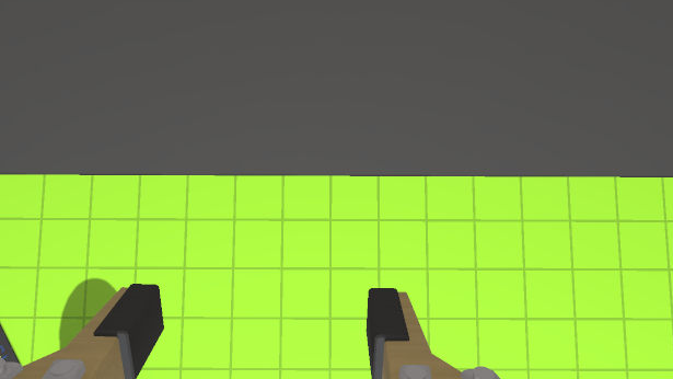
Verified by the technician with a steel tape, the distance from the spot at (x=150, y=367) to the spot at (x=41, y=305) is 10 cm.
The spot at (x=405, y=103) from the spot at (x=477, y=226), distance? Measured point to point, the spot at (x=405, y=103) and the spot at (x=477, y=226) are 12 cm apart.
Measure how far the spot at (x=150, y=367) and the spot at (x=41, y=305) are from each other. Straight-line distance, the spot at (x=150, y=367) to the spot at (x=41, y=305): 10 cm.
